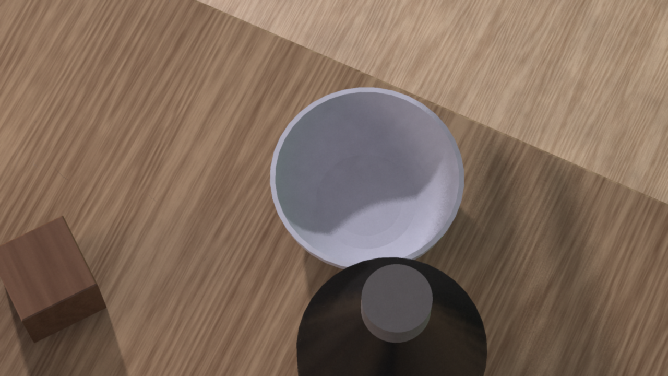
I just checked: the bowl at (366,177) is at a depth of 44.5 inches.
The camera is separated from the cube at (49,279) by 41.8 inches.
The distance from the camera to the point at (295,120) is 43.2 inches.
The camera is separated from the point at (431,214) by 43.7 inches.
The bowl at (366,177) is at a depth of 44.5 inches.
